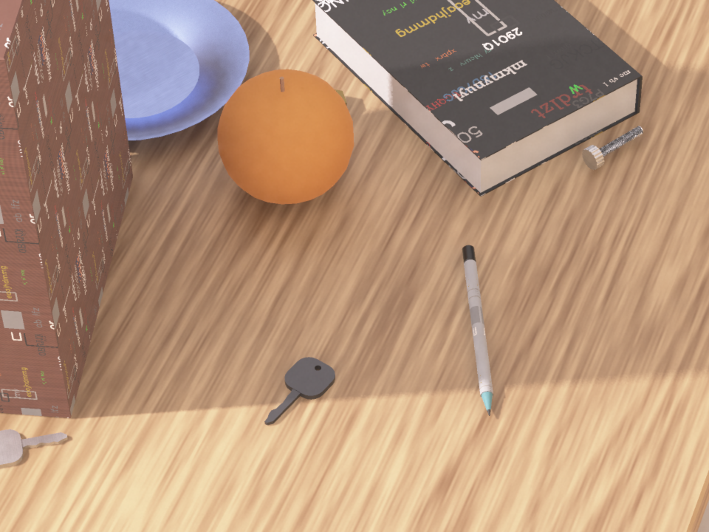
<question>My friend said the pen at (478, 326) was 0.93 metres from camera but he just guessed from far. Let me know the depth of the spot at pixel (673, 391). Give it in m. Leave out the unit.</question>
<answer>1.35</answer>
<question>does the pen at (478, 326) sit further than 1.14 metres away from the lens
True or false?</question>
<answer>true</answer>
